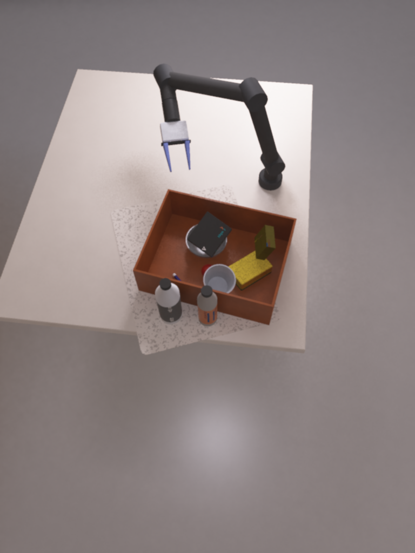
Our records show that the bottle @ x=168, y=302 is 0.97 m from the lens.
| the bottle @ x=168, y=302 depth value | 0.97 m |
